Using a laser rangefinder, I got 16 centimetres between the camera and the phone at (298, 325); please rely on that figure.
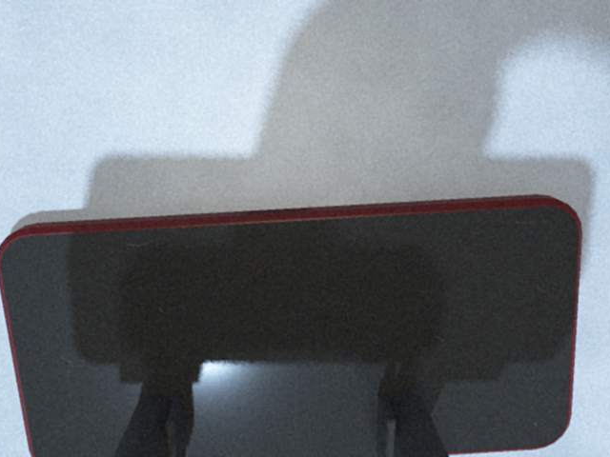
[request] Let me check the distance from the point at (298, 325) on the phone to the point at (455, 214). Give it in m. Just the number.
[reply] 0.048
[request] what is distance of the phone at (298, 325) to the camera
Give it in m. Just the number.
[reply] 0.16
